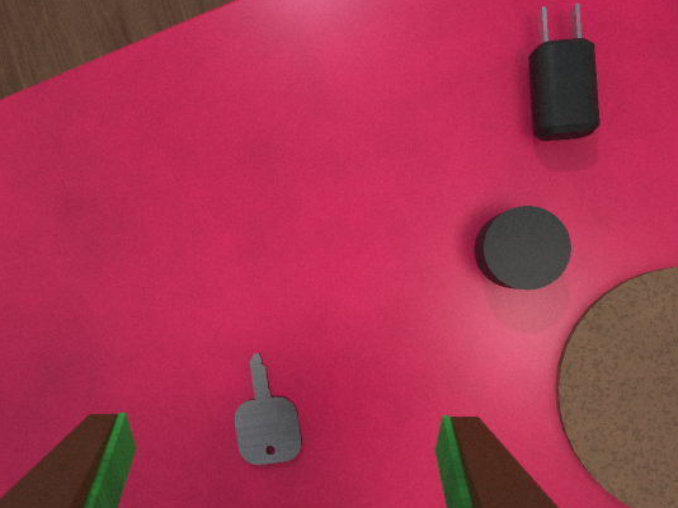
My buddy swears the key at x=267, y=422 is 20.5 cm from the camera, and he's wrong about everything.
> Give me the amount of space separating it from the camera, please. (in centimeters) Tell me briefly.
The camera is 22.9 cm from the key at x=267, y=422.
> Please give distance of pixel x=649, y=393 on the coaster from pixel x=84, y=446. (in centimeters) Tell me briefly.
About 20.9 cm, straight-line.
